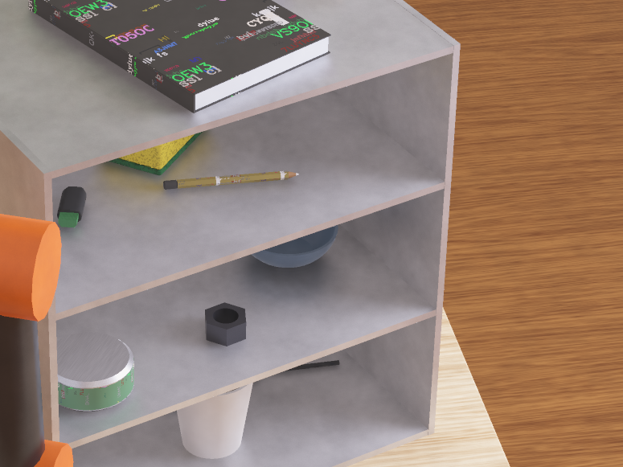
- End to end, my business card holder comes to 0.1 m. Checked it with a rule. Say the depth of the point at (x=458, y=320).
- about 4.19 m
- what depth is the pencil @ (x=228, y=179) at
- about 2.59 m
